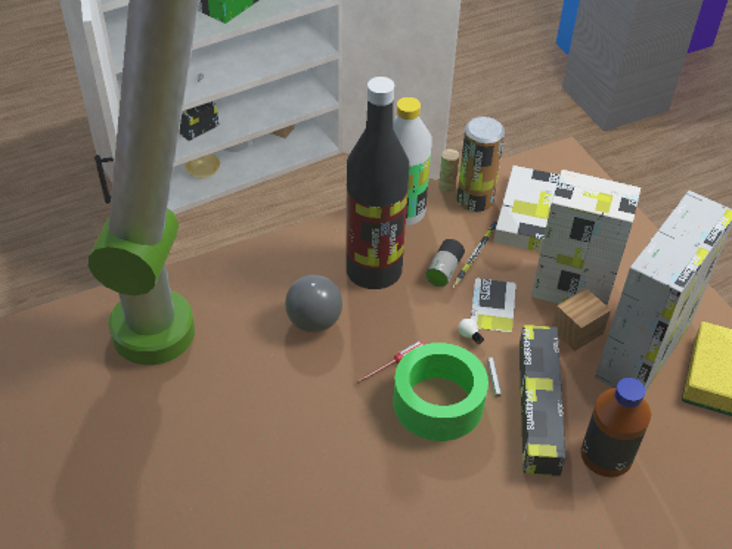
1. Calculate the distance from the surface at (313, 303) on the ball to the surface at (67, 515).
14.7 in
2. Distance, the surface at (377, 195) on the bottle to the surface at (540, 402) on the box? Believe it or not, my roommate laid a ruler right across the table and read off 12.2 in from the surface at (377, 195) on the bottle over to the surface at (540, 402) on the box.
12.2 in
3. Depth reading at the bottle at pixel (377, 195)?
47.6 in
